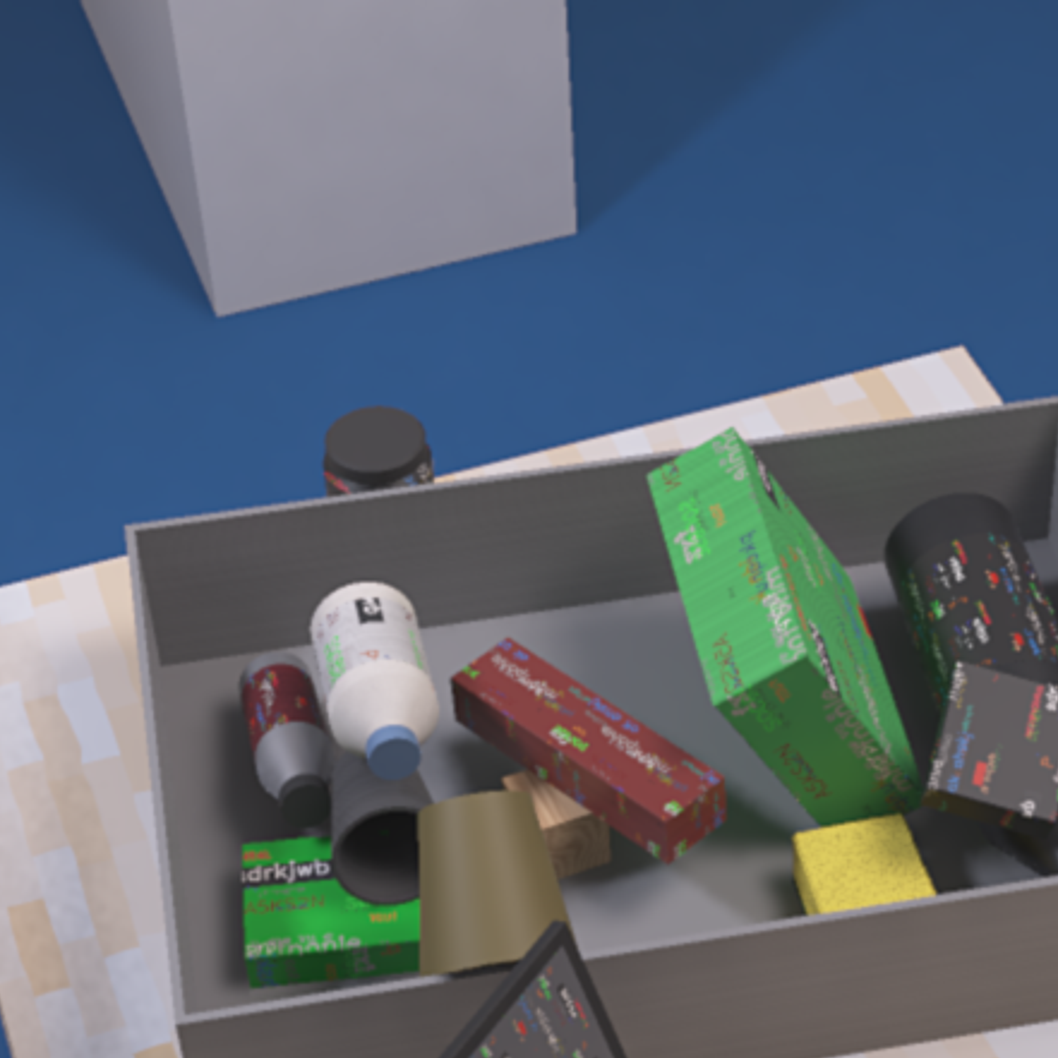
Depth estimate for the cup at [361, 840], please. It's 1.78 m away.
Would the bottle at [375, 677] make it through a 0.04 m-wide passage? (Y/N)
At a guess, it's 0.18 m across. N.
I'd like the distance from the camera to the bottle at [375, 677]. Close to 1.72 m.
